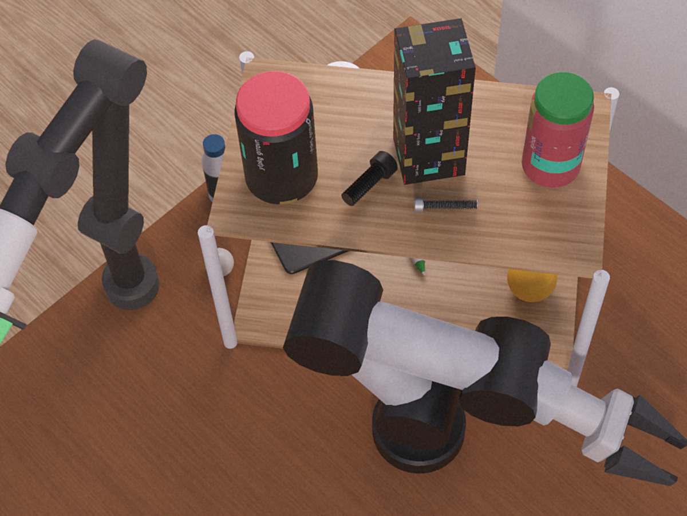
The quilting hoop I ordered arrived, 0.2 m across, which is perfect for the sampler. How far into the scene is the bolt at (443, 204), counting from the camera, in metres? 1.49 m.
